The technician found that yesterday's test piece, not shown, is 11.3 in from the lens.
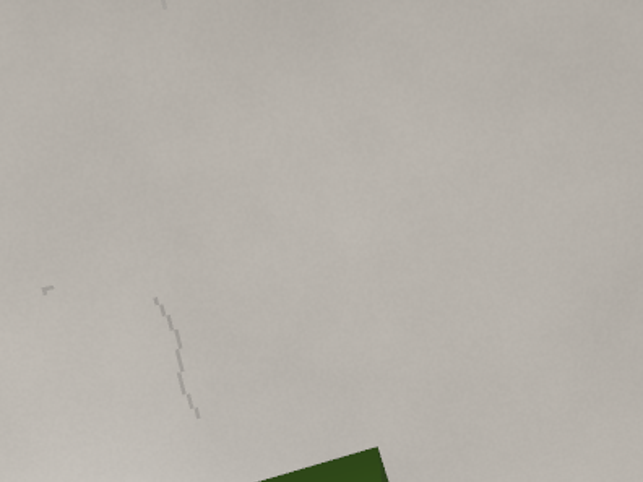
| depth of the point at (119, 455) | 6.8 in. |
